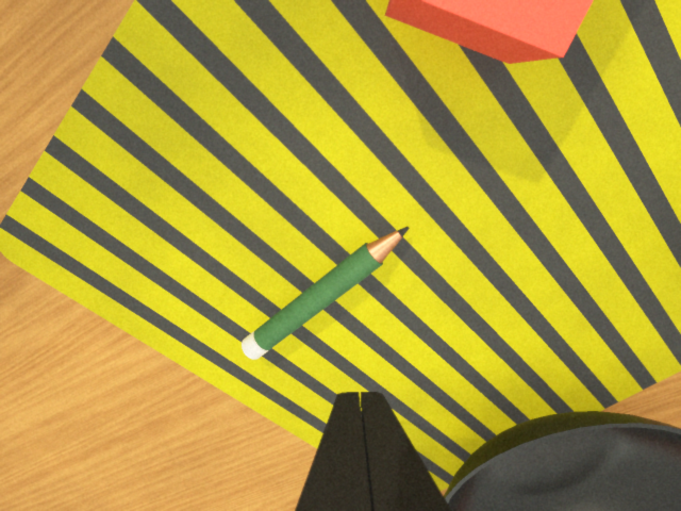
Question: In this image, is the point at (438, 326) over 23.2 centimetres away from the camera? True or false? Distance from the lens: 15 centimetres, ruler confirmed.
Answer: False

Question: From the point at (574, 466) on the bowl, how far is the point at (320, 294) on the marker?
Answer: I get 19 centimetres.

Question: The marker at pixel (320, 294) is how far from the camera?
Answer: Depth: 13 centimetres.

